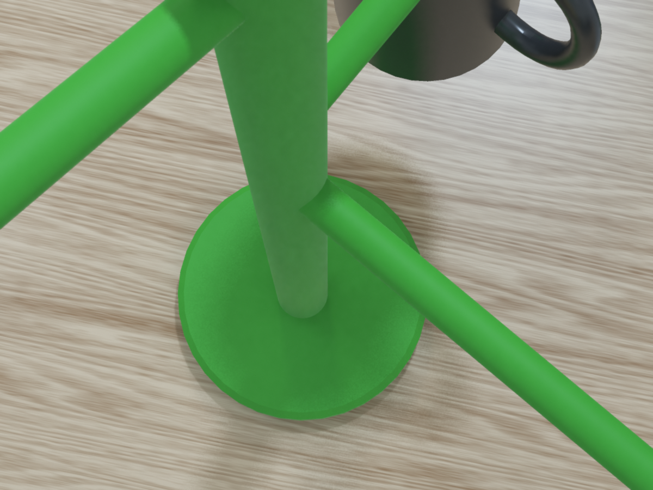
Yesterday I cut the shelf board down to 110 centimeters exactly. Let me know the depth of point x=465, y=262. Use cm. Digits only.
65.9

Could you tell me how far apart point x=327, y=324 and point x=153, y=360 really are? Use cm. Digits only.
8.2

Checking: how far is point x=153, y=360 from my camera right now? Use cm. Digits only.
65.2

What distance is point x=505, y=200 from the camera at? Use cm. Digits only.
66.5

